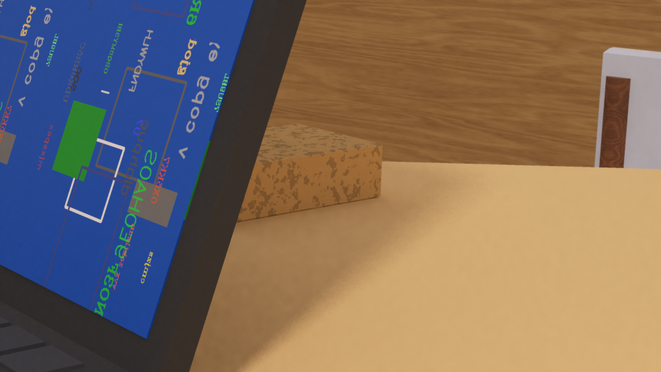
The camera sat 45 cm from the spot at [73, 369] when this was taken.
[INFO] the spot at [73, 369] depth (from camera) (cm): 45
